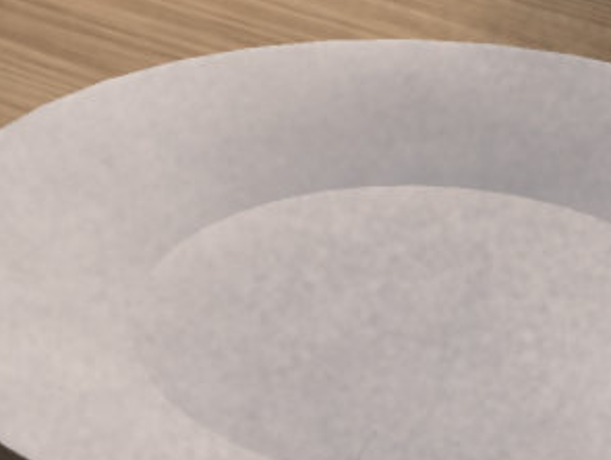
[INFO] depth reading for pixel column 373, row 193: 653 mm
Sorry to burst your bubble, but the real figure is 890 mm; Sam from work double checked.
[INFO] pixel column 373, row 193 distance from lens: 890 mm
